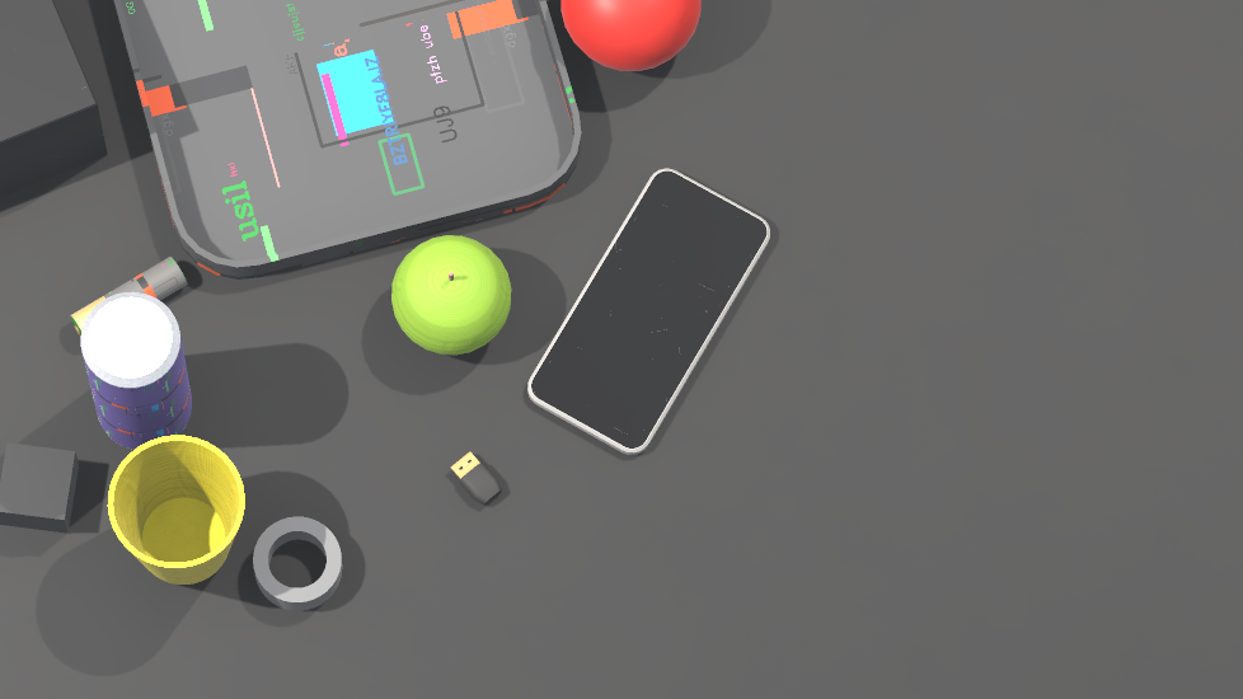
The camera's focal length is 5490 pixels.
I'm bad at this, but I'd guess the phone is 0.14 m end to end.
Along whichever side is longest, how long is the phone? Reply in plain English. Probably 0.15 m.
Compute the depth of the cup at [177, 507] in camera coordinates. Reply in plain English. The camera is 3.01 m from the cup at [177, 507].
